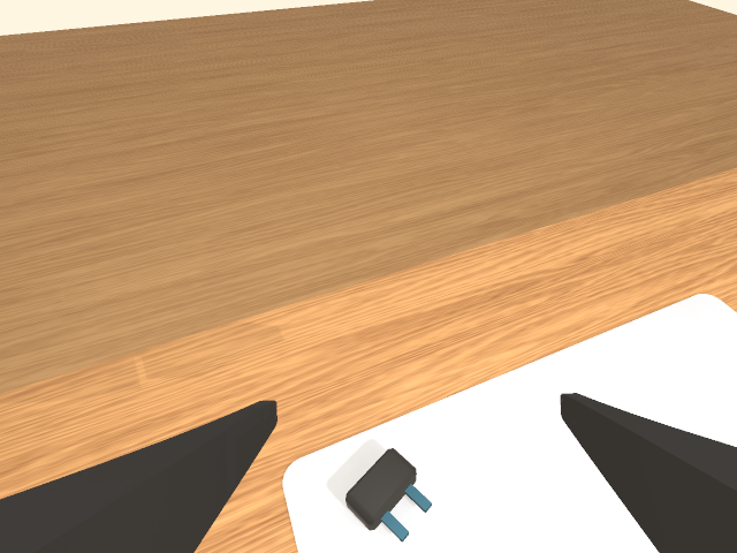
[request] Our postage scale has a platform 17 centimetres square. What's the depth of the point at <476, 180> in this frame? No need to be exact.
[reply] 197 centimetres
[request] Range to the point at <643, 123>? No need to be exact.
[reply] 230 centimetres
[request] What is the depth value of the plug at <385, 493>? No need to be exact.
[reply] 28 centimetres
